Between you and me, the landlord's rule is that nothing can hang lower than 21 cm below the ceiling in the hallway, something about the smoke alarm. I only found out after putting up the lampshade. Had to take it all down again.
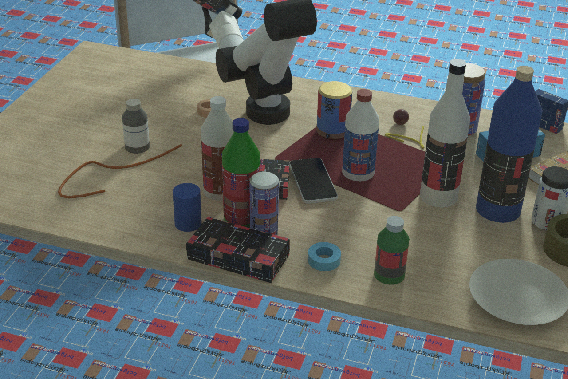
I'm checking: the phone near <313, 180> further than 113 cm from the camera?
yes
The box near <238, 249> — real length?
17 cm
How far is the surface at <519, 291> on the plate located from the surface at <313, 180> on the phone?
48 cm
